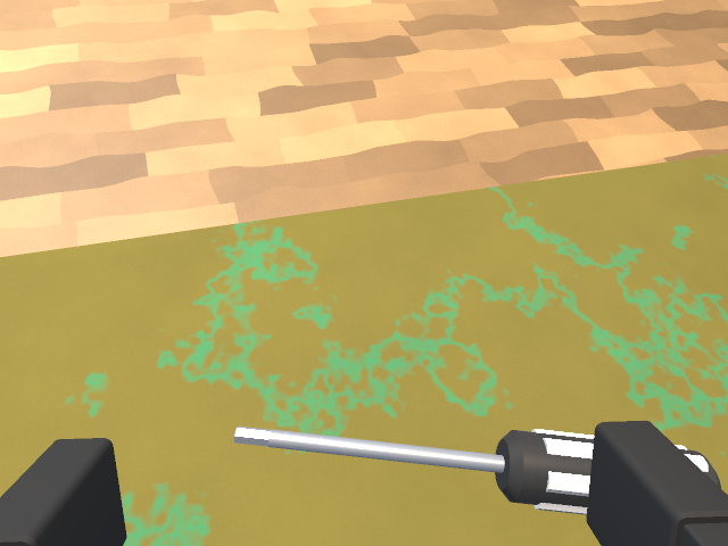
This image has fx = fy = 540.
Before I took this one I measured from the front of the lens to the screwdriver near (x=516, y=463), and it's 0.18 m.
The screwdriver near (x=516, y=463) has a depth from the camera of 0.18 m.
